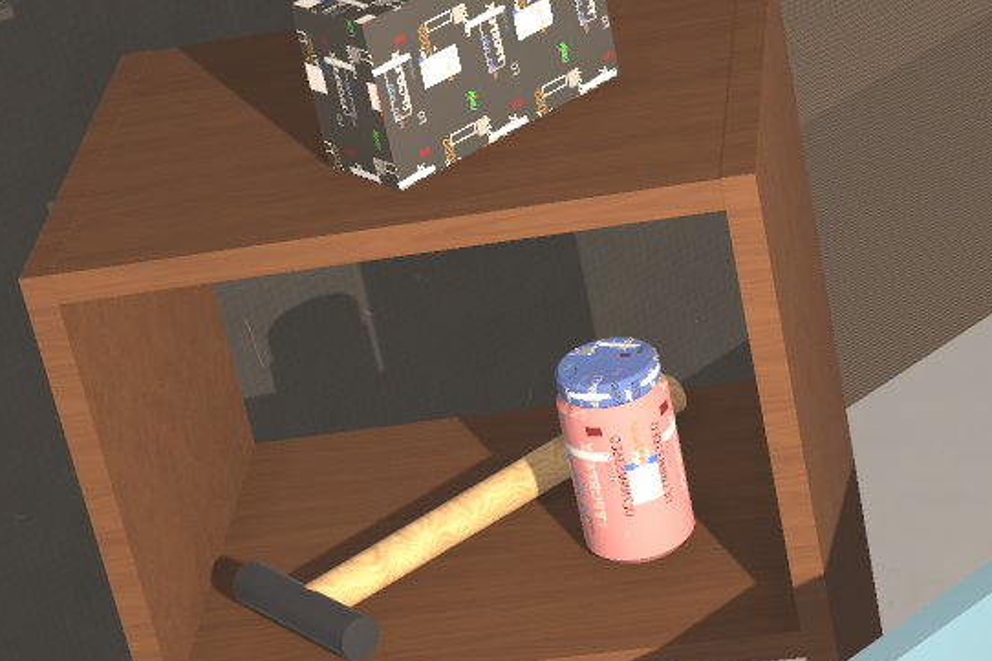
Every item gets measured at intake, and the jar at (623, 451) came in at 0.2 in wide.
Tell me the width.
0.2 in can't be right. It looks like about 0.2 feet.
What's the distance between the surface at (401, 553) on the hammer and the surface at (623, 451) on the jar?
0.5 feet
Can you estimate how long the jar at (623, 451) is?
0.4 feet
